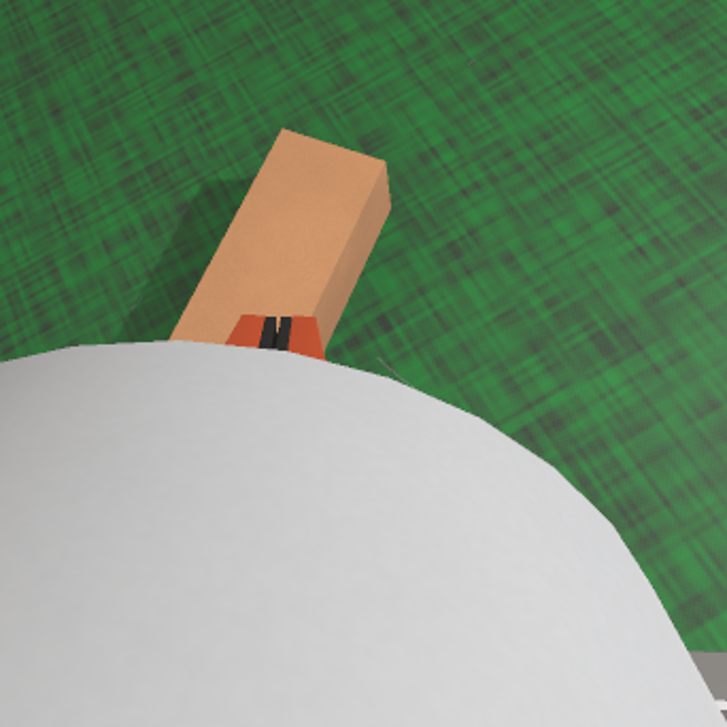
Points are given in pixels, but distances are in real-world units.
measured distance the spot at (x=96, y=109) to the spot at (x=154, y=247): 7 centimeters
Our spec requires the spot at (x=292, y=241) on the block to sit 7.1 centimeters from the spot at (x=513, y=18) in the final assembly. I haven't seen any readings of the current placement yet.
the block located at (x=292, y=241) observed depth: 19.8 centimeters
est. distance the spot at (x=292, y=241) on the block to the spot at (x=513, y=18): 13.2 centimeters
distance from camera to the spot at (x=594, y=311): 21.6 centimeters
